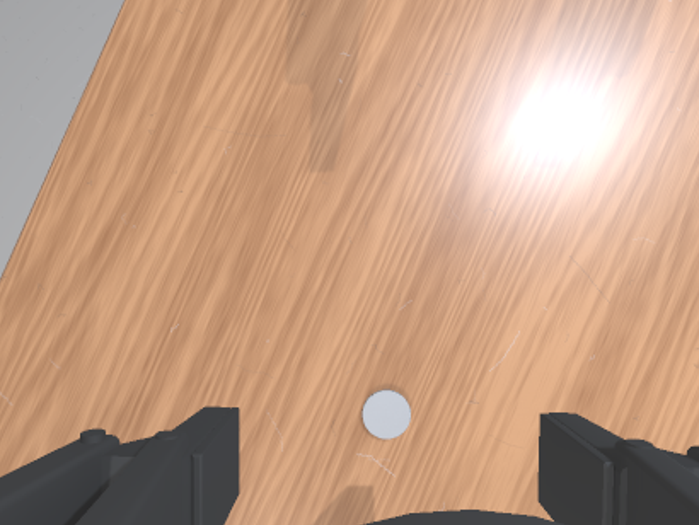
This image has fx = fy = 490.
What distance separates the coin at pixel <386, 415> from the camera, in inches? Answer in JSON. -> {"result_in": 7.9}
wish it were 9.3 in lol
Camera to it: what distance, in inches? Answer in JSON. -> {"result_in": 7.9}
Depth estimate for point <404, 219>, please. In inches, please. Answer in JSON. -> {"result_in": 8.3}
